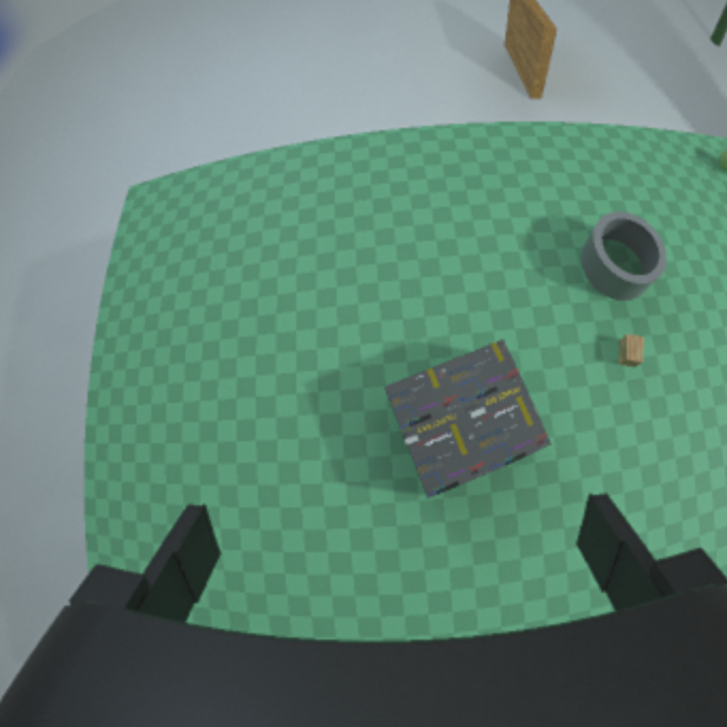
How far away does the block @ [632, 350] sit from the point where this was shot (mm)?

386

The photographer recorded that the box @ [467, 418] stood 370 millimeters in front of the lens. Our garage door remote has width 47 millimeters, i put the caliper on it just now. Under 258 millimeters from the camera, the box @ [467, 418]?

No.

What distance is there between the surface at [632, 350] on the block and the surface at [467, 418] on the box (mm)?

210

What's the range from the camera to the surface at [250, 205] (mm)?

546

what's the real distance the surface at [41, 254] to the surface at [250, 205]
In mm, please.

1984

